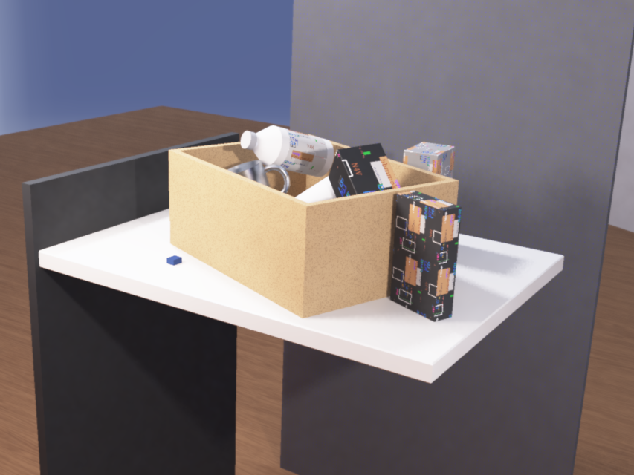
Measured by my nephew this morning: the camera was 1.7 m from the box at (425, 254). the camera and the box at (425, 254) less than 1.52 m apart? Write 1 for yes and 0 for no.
0
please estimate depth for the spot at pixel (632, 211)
6 m.
